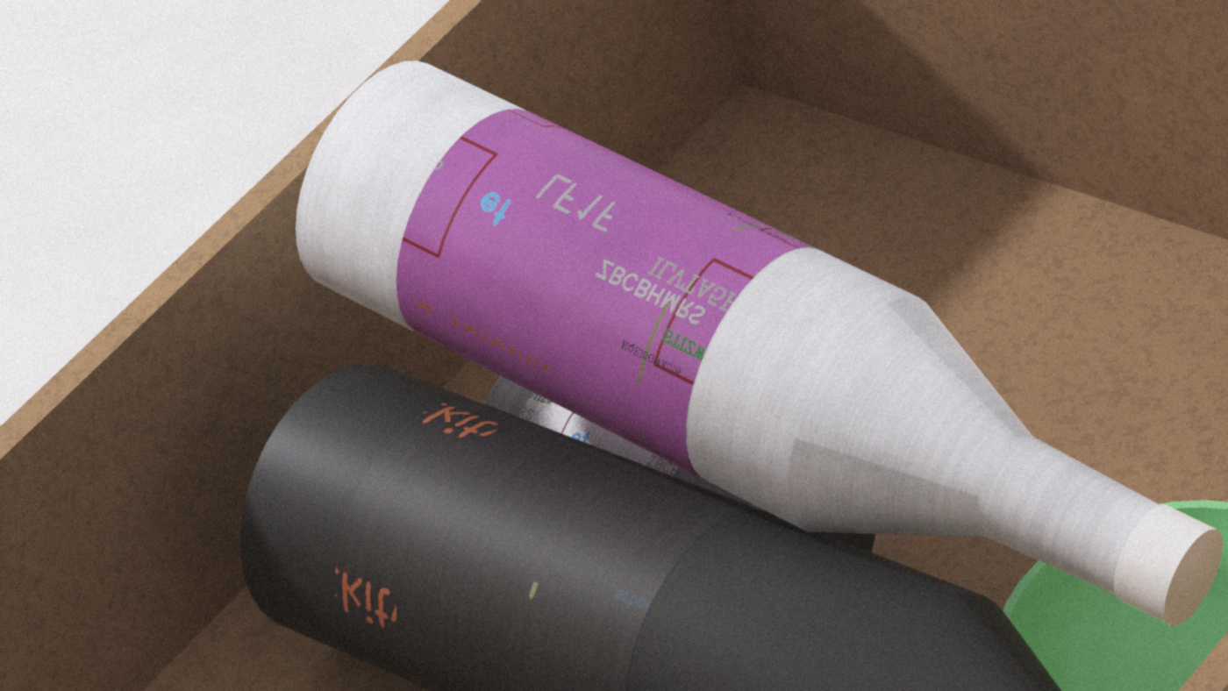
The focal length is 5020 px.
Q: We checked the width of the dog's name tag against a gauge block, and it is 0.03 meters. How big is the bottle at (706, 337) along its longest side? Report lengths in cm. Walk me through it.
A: Depth: about 147.2 cm
Opposite edges: (319, 143), (1210, 588)
Apparent size = sqrt((1210 - 319)^2 + (588 - 143)^2) = 996 px
Physical size = depth * apparent size / focal length = 147.2 * 996 / 5020 = 29.2 cm
